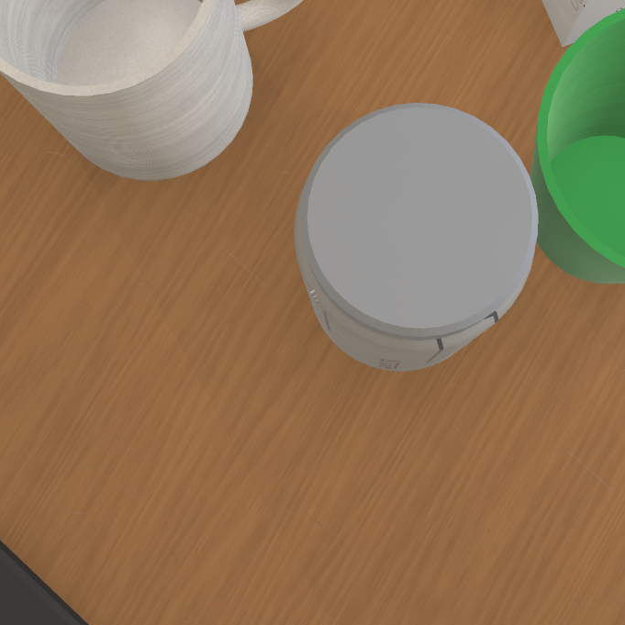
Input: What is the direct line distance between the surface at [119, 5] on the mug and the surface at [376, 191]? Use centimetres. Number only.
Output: 18.2
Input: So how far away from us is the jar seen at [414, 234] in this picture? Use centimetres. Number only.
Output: 25.1
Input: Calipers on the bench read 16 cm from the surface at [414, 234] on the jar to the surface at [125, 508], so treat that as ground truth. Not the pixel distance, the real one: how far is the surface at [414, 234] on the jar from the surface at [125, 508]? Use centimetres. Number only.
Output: 16
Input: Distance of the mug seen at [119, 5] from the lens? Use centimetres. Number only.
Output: 34.9
